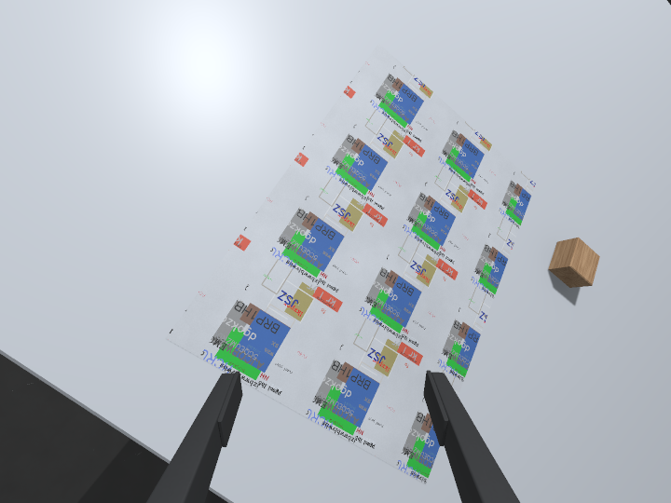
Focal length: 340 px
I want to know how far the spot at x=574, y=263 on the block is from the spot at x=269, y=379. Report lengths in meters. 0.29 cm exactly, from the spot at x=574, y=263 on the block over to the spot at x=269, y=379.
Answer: It looks closer to 0.292 m, so I'd double-check that 0.29 cm.
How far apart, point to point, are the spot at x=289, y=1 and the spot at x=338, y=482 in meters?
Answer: Somewhere around 0.365 m.
